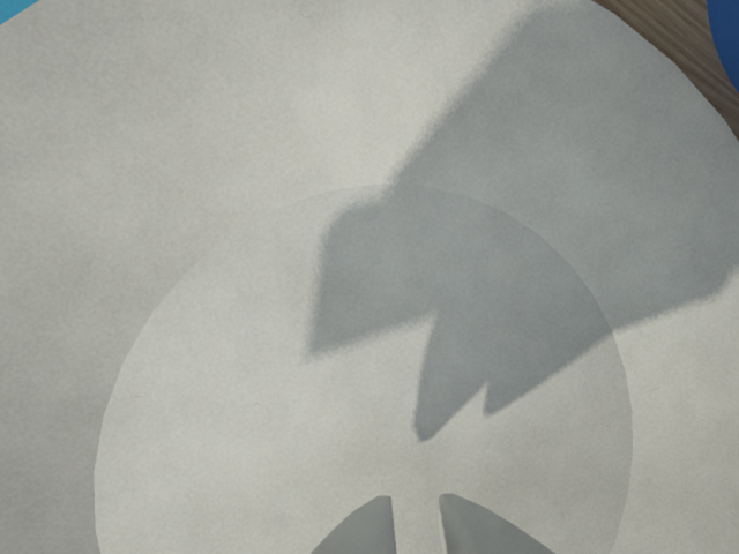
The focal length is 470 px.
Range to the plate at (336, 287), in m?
about 0.122 metres
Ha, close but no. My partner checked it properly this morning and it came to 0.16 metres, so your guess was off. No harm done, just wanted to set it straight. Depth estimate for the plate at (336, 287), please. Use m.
0.16 metres
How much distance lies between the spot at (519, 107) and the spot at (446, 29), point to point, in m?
about 0.037 metres
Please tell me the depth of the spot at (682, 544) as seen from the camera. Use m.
about 0.187 metres
